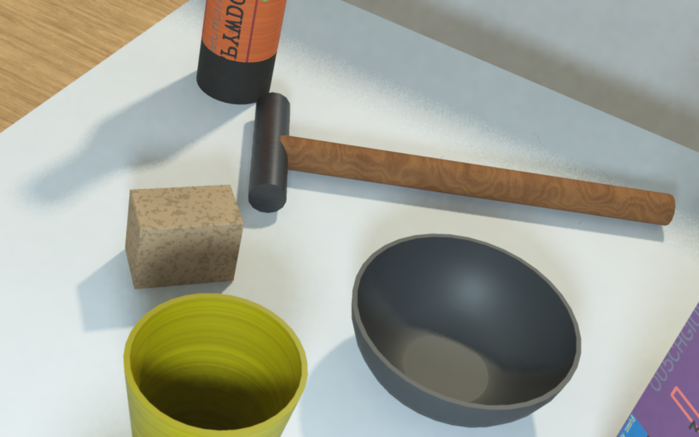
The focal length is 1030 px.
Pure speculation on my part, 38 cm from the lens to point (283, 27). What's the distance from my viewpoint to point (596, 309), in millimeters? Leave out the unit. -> 722
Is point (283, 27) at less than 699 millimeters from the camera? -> no
